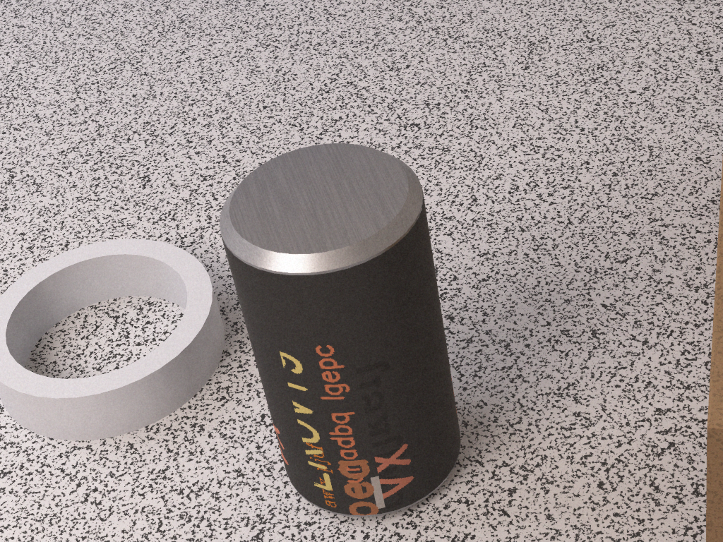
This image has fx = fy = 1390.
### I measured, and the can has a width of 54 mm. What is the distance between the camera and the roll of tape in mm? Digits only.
452

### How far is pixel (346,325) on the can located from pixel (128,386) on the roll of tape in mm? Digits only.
114

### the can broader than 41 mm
yes

